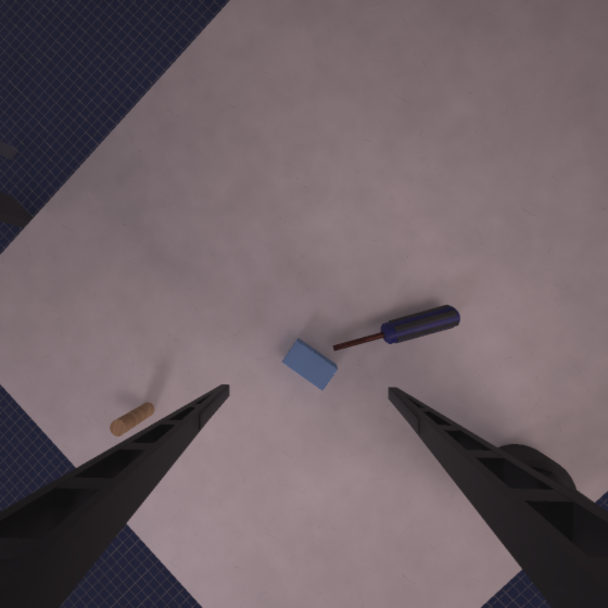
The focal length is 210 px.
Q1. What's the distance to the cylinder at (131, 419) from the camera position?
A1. Around 23 cm.

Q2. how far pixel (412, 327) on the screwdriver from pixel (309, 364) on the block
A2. ~11.5 cm

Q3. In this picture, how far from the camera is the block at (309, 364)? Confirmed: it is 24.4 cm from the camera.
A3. 24.4 cm, as you mentioned.

